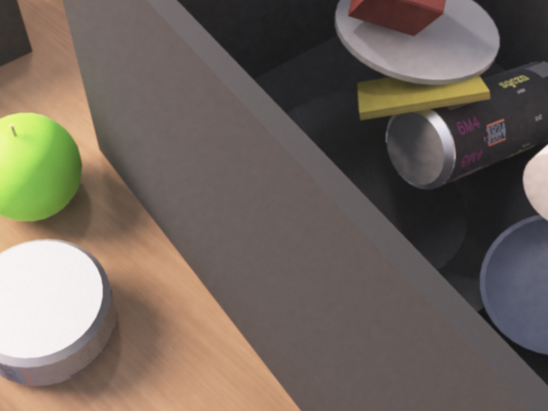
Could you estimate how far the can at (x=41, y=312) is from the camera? 48.9 centimetres
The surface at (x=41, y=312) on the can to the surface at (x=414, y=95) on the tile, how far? 25.2 centimetres
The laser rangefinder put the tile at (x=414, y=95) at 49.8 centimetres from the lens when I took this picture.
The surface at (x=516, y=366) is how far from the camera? 27.5 centimetres
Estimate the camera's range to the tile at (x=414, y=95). 49.8 centimetres
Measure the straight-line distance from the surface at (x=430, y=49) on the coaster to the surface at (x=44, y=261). 26.7 centimetres
